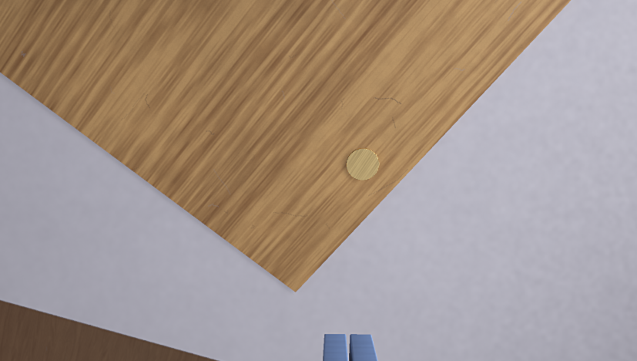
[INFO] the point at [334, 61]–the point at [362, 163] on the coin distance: 3 in
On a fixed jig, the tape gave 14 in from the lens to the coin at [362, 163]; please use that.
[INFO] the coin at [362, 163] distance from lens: 14 in
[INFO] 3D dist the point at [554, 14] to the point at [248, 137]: 9 in
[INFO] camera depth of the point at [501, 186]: 14 in
